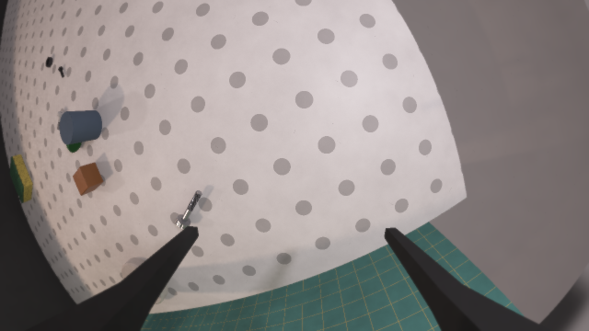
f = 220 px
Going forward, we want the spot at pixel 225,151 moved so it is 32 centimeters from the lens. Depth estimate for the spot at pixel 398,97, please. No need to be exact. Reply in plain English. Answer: 22 centimeters, roughly.
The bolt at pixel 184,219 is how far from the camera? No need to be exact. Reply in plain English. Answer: About 24 centimeters.
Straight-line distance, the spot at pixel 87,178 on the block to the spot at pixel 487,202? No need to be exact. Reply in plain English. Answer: Roughly 150 centimeters.
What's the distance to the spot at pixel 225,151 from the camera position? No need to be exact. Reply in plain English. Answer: Depth: 24 centimeters.
